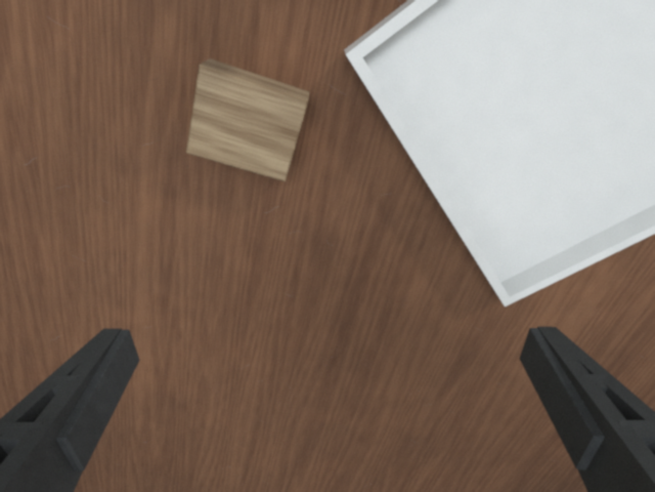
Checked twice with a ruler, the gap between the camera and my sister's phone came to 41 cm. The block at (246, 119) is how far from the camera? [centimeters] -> 23.3 cm
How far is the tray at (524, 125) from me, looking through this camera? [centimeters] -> 25.8 cm
